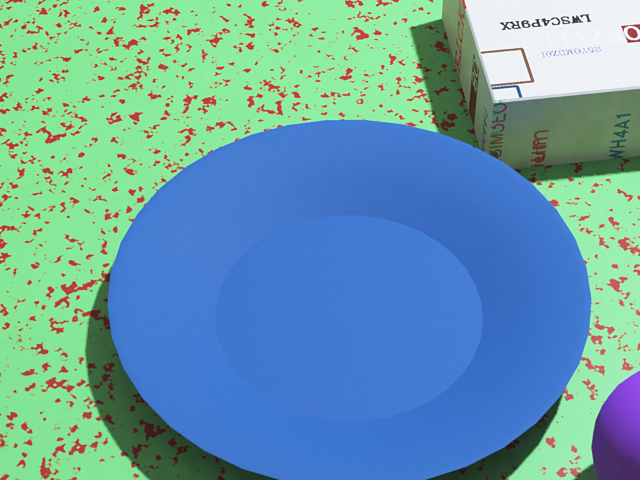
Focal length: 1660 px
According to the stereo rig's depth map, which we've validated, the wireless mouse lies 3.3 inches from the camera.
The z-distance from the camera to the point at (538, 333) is 23.4 inches.
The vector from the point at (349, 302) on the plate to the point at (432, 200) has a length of 2.3 inches.
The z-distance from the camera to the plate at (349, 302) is 24.3 inches.
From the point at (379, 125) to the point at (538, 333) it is 4.5 inches.
